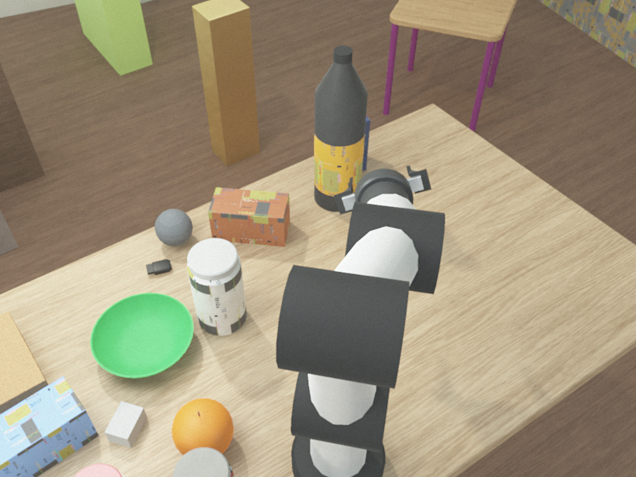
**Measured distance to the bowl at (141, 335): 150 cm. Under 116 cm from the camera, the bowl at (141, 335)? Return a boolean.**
False

